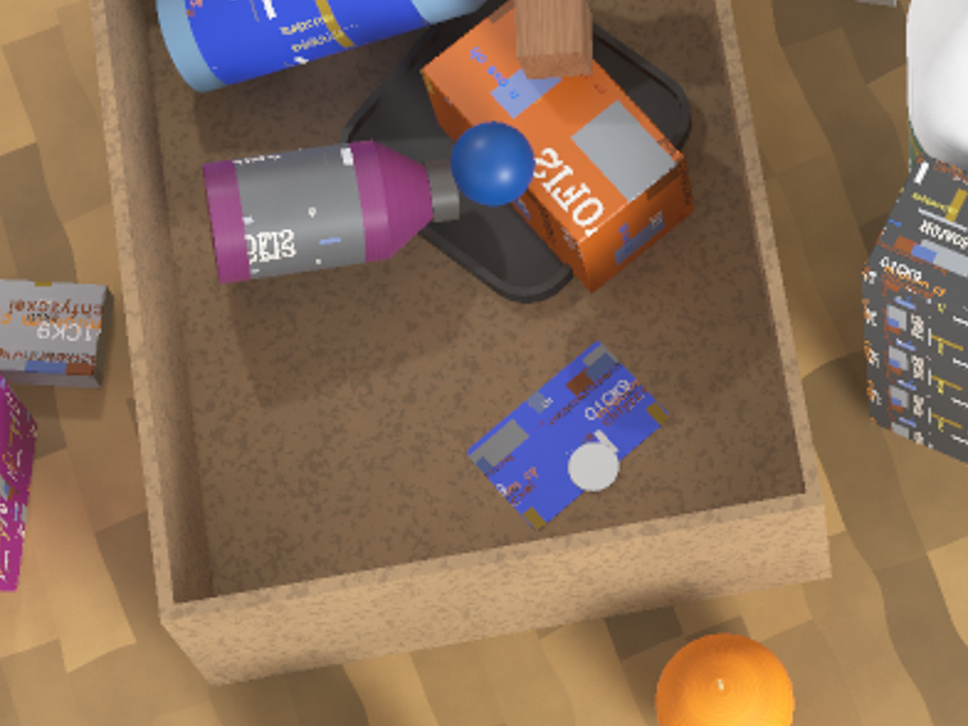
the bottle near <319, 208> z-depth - 1.71 metres
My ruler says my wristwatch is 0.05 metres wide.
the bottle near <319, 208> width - 0.06 metres
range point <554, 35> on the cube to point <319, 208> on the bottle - 0.14 metres
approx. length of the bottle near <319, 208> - 0.12 metres
